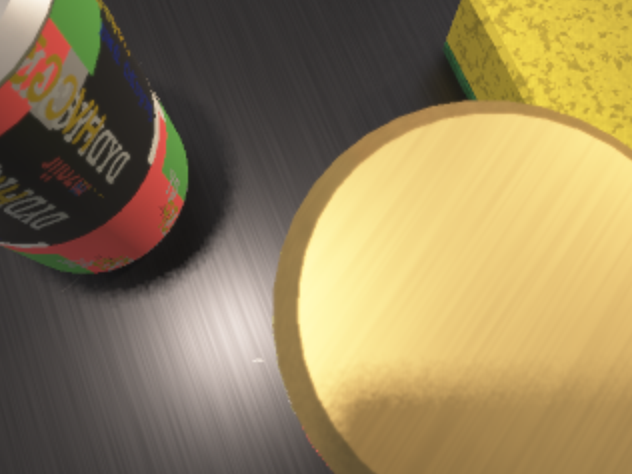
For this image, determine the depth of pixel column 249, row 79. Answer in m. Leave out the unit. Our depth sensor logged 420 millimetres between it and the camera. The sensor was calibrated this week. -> 0.42
